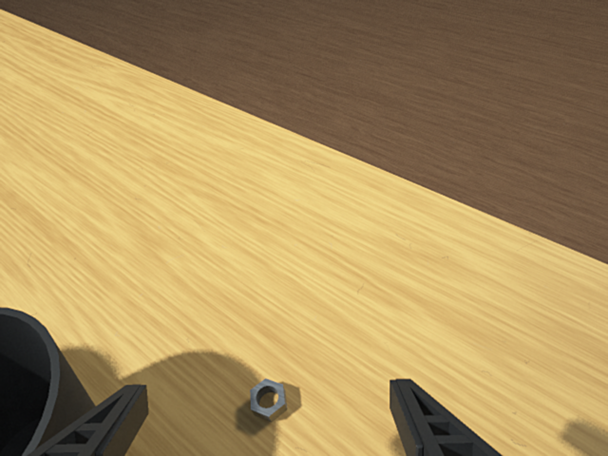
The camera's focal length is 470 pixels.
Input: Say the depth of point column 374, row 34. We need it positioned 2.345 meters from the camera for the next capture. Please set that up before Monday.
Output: About 1.853 meters.
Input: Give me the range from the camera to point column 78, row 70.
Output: About 0.466 meters.
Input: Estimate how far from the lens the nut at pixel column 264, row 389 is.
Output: About 0.226 meters.
